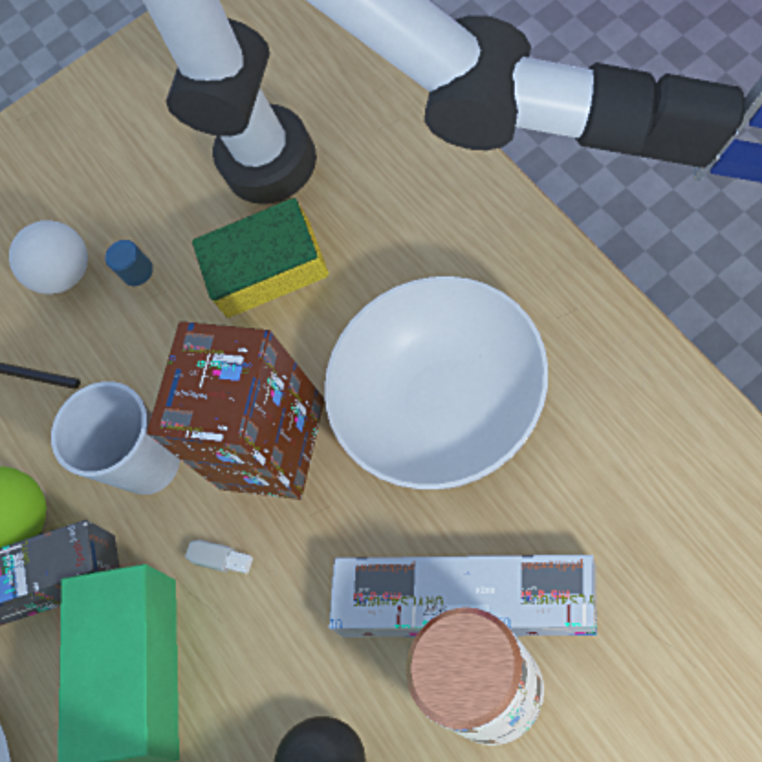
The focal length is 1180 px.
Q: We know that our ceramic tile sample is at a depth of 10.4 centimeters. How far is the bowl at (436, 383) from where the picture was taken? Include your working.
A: Real size ≈ 15.4 cm
Opposite edges: (326, 382), (546, 382)
Size in pixels = 546 - 326 = 220 px
Distance from the camera = focal length × real size / size in pixels = 1180 × 15.4 / 220 = 82.6 cm
